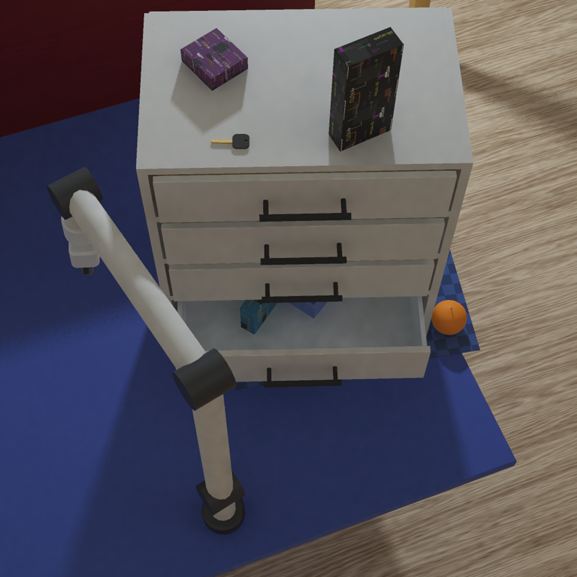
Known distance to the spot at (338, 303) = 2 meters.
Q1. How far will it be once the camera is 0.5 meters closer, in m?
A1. 1.5 meters

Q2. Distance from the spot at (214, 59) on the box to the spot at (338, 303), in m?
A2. 0.59 meters

